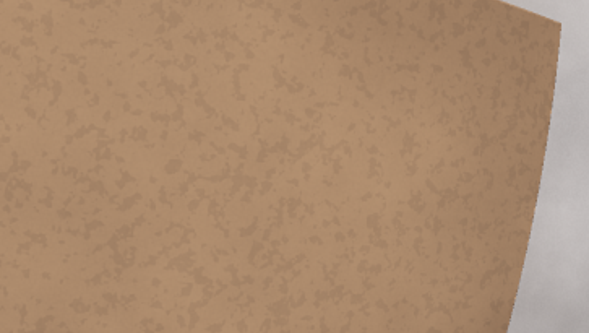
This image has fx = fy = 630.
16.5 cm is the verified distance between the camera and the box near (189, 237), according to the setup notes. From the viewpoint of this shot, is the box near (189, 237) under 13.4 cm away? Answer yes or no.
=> No.
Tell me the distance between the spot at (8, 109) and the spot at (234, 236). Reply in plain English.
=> I get 6.9 cm.
